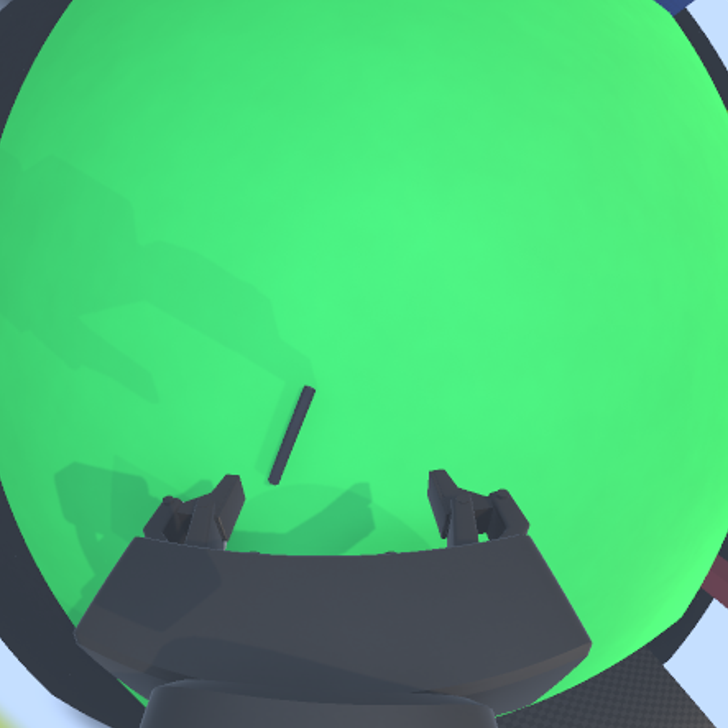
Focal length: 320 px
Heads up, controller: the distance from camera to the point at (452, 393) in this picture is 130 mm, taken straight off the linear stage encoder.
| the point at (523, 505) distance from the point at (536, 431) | 40 mm |
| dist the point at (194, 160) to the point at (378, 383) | 128 mm |
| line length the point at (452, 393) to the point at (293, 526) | 93 mm |
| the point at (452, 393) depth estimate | 130 mm |
